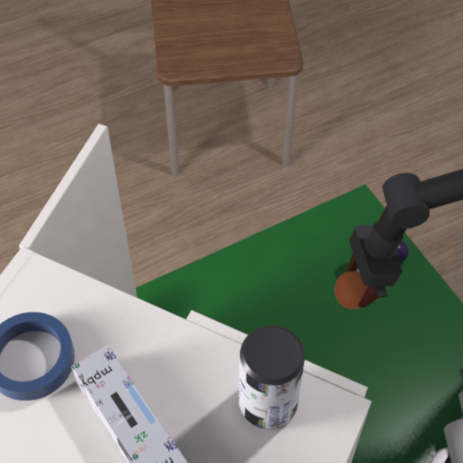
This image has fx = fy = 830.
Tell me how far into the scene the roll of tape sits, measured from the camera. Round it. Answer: ~98 centimeters
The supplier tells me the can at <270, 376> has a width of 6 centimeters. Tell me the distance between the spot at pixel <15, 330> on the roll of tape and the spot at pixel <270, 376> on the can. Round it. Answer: ~31 centimeters
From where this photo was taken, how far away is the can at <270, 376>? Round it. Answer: ~78 centimeters
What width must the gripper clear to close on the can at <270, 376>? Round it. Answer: 6 centimeters
